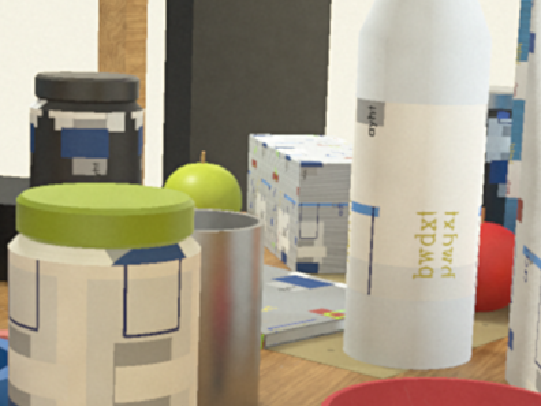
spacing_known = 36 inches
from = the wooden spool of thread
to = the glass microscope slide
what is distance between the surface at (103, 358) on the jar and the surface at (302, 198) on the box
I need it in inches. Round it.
Roughly 20 inches in a straight line.

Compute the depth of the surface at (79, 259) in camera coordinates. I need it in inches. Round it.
It's roughly 19 inches from the lens.

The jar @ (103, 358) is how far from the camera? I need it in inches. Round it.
Maybe 19 inches.

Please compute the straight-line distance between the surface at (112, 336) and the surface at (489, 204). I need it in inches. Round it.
I get 22 inches.

